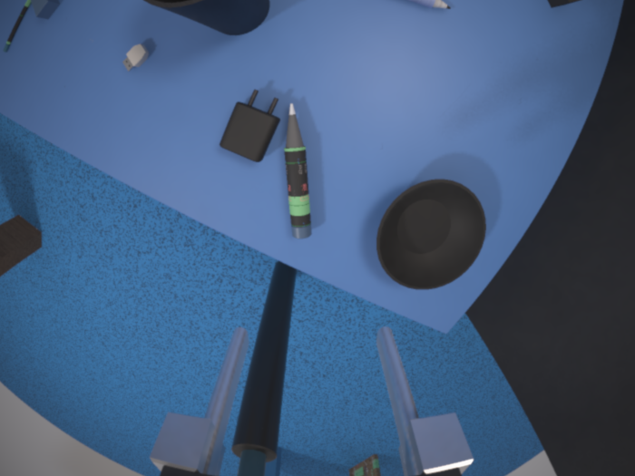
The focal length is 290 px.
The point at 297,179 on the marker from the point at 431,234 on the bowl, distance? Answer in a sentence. Measured point to point, the point at 297,179 on the marker and the point at 431,234 on the bowl are 14.6 cm apart.
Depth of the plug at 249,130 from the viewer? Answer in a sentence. The z-distance from the camera to the plug at 249,130 is 22.5 cm.
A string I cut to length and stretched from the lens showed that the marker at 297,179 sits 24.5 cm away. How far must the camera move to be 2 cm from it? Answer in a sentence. That would be 22.5 cm.
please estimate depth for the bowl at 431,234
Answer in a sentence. The camera sees the bowl at 431,234 at a depth of 28.1 cm.
